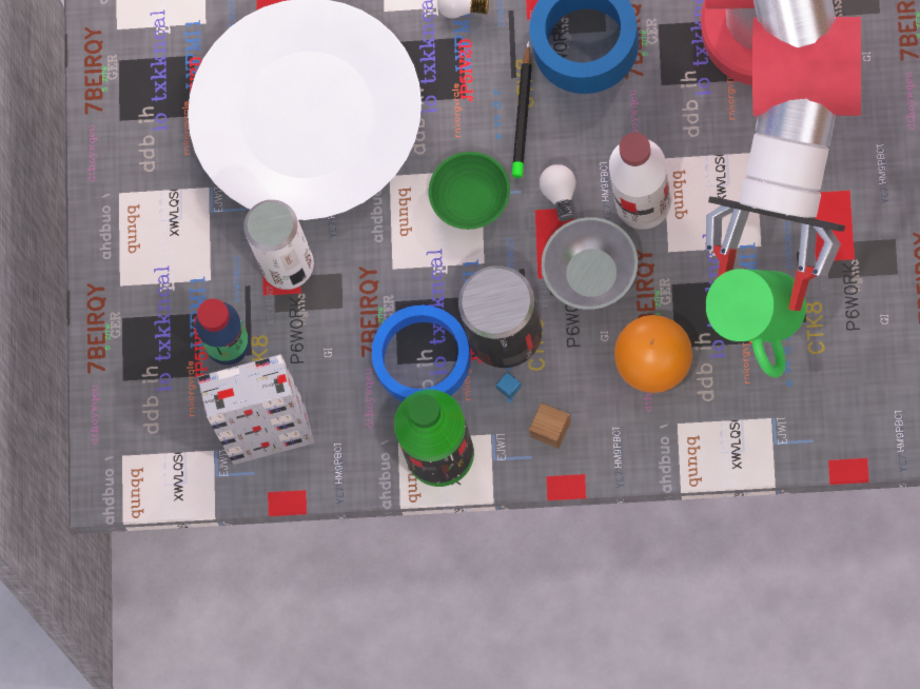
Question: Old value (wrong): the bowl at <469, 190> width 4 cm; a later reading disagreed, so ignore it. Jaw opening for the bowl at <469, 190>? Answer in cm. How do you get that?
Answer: Depth ≈ 413.7 cm
Edges: (441, 163), (496, 217)
Size in pixels = √((496 - 441)² + (217 - 163)²) = 77 px
Focal length ≈ 4130 px
True size = depth · size in pixels / focal length = 413.7 · 77 / 4130 = 7.7 cm
